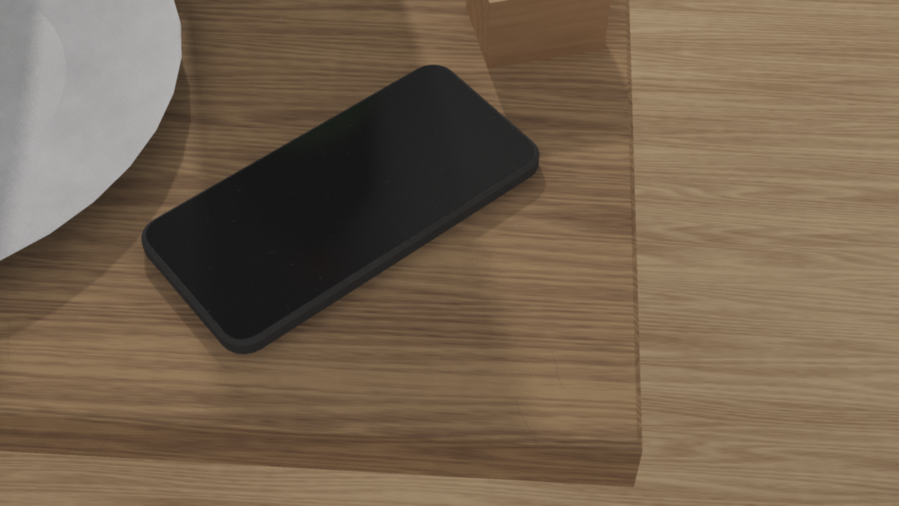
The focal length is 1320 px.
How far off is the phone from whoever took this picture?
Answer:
49 cm
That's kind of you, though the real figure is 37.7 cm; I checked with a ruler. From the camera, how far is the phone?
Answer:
37.7 cm
